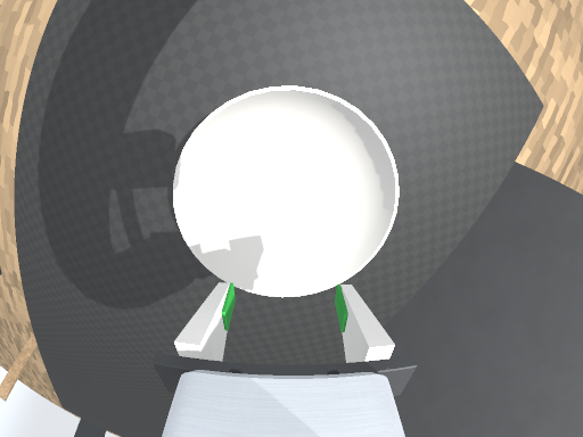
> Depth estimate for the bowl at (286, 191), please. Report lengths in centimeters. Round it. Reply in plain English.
Close to 26 centimeters.
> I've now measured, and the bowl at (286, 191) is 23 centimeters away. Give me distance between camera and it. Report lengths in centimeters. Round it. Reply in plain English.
Using the given value, 23 centimeters.
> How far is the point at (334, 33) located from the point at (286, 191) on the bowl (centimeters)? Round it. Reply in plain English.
I get 14 centimeters.
